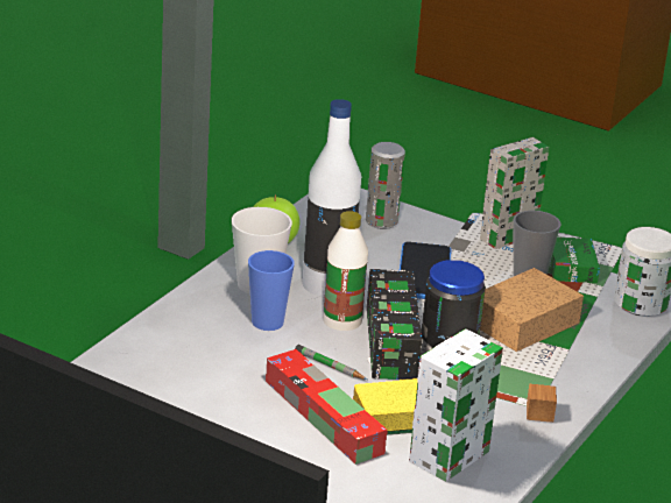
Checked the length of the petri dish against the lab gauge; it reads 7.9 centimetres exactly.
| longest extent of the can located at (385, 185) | 14 centimetres |
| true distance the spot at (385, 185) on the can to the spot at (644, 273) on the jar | 44 centimetres |
